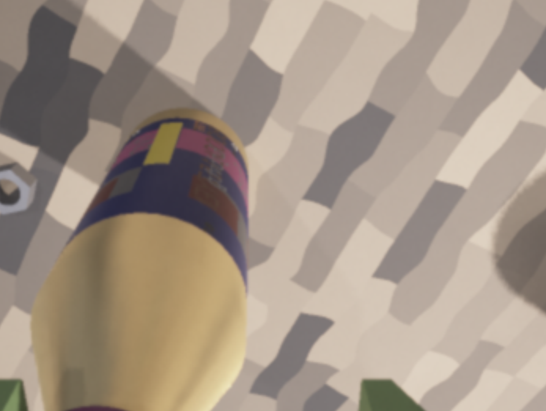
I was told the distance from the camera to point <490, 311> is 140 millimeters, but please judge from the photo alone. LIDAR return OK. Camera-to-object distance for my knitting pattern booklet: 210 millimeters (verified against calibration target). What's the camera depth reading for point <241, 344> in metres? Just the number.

0.159

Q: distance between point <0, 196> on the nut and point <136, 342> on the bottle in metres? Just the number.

0.17

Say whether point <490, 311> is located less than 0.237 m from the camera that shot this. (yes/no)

no

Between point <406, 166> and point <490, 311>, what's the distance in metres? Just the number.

0.09

